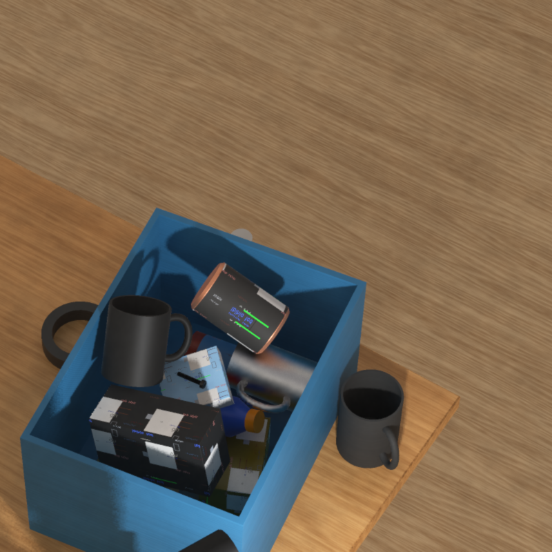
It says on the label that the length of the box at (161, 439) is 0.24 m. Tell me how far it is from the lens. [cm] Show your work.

Physical span = 24.0 cm (given)
Edge pixels: (89, 422), (228, 456)
Span in pixels = sqrt((228 - 89)^2 + (456 - 422)^2) = 143 px
Focal length: about 2260 px
Distance from the camera = focal length * physical span / span in pixels = 2260 * 24.0 / 143 = 379.3 cm
